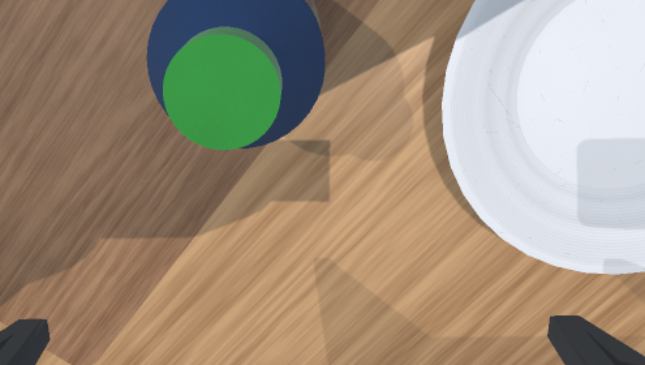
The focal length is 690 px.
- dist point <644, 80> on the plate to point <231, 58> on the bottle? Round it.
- Approx. 0.21 metres
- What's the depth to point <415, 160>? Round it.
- Approx. 0.32 metres
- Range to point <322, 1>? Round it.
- Approx. 0.3 metres
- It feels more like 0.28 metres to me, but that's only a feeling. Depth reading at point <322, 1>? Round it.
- Approx. 0.3 metres
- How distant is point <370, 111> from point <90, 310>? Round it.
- Approx. 0.17 metres
